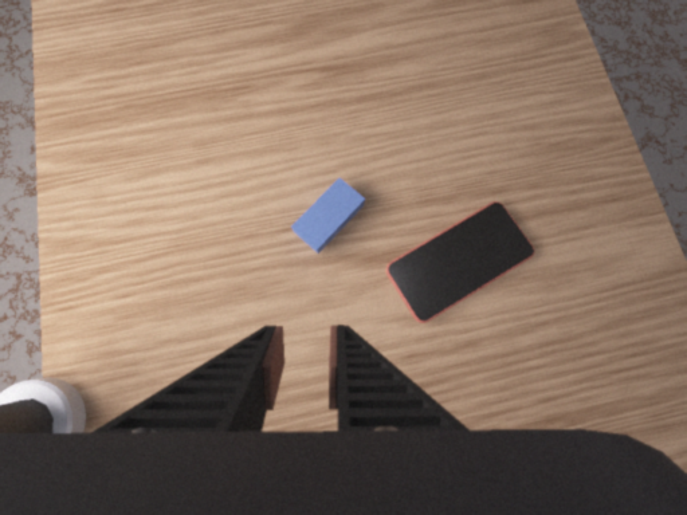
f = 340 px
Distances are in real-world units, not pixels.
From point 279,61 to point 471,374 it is 439 mm.
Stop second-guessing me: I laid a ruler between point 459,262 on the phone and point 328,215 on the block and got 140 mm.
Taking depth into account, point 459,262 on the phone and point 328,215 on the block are 140 mm apart.
